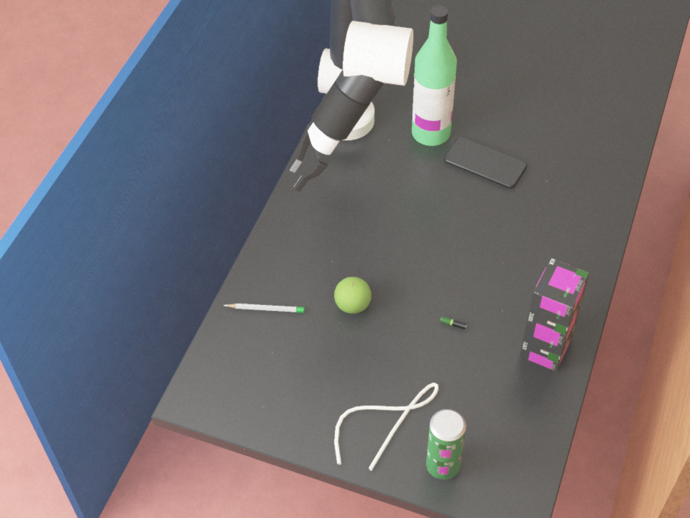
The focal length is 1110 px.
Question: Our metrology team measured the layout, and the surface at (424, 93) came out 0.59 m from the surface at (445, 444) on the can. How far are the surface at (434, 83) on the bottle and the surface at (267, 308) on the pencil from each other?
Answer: approx. 0.42 m

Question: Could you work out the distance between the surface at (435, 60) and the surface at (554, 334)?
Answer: approx. 0.46 m

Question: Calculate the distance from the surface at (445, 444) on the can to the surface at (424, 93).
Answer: 0.59 m

